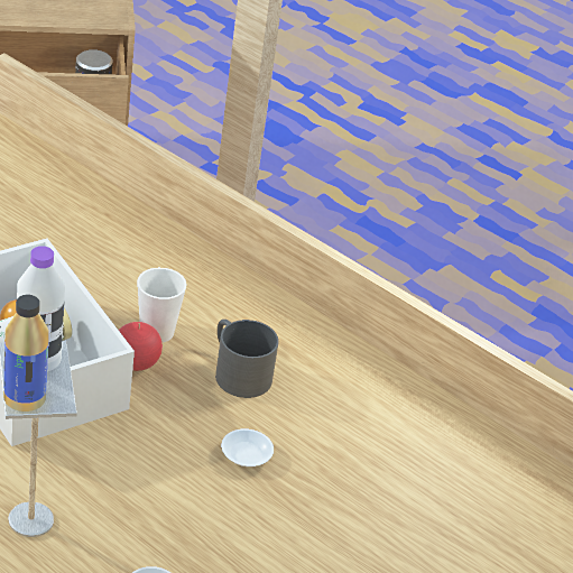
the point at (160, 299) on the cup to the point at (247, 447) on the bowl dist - 28 centimeters
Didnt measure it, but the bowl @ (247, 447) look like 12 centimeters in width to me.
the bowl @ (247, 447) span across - 8 centimeters
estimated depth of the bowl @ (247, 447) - 260 centimeters
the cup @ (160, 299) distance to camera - 270 centimeters
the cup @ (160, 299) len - 10 centimeters
